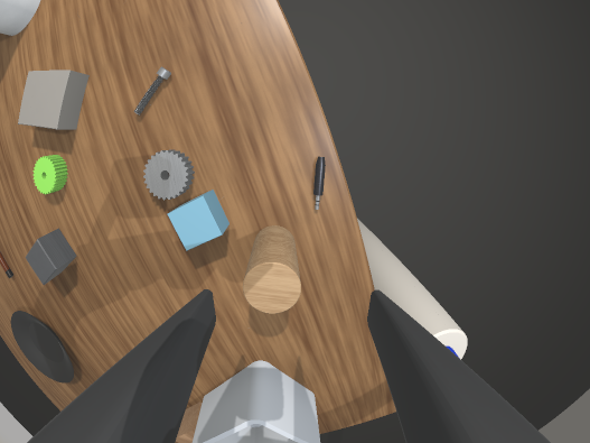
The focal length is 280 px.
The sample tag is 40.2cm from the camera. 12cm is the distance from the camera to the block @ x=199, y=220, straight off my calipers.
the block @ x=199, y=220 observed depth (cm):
12
